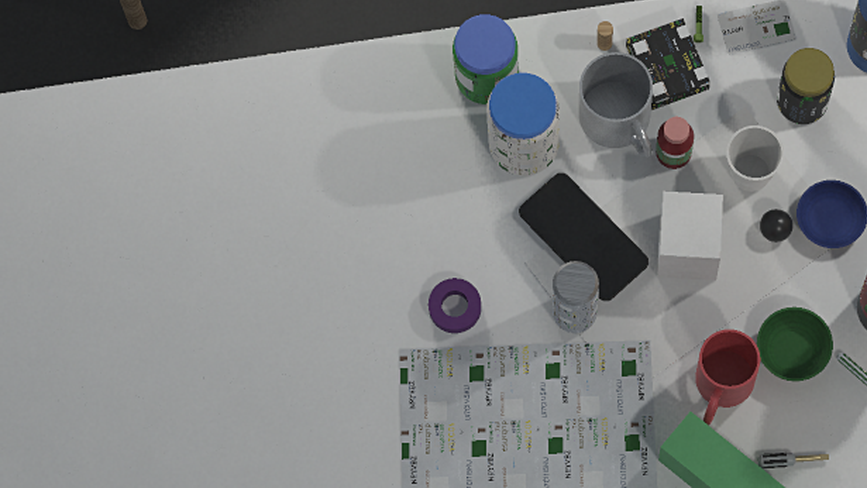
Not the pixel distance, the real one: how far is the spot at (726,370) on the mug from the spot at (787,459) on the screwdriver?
0.13 m
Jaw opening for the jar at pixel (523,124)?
0.08 m
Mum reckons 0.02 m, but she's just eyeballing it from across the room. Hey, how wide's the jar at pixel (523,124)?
0.08 m
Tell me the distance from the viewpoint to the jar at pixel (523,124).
3.43 m
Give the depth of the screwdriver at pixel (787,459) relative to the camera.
3.44 m
